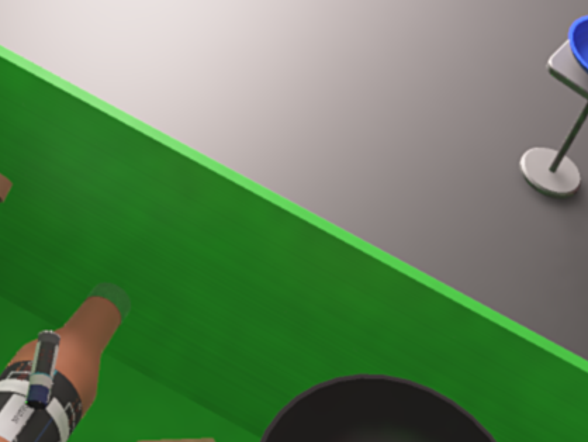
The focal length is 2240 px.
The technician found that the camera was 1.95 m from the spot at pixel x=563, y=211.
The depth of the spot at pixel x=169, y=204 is 1.56 m.
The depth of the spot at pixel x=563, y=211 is 1.95 m.
